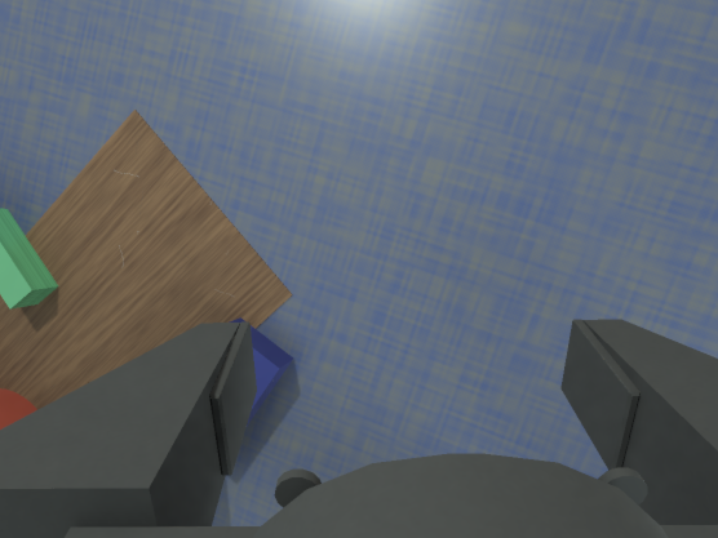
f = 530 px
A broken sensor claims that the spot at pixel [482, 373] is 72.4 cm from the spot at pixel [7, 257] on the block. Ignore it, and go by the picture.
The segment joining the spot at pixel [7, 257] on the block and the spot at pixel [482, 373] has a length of 40.6 cm.
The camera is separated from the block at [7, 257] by 45.1 cm.
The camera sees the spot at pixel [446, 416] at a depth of 41.1 cm.
